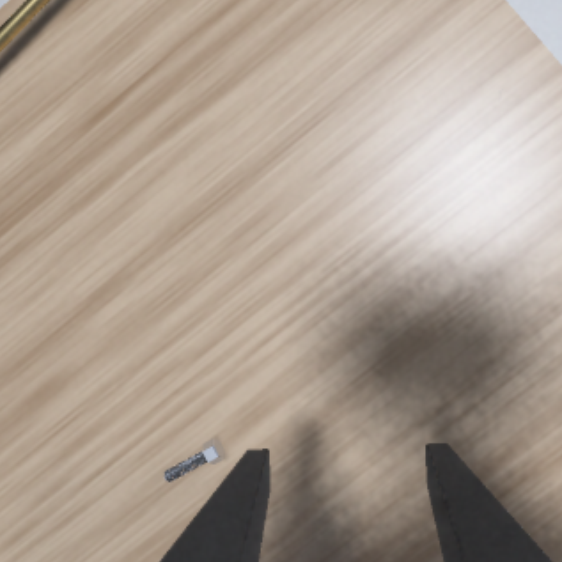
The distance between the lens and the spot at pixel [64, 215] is 10 in.
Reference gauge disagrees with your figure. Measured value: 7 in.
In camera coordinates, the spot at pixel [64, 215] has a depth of 7 in.
